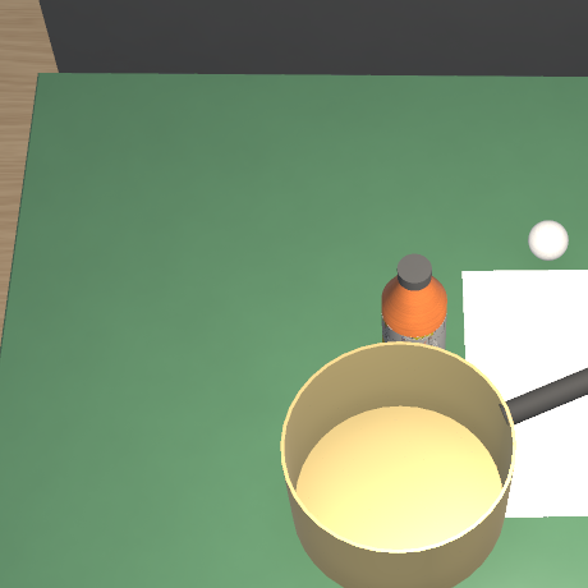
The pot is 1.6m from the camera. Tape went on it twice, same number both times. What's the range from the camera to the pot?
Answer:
No need to estimate: it's 1.6m.
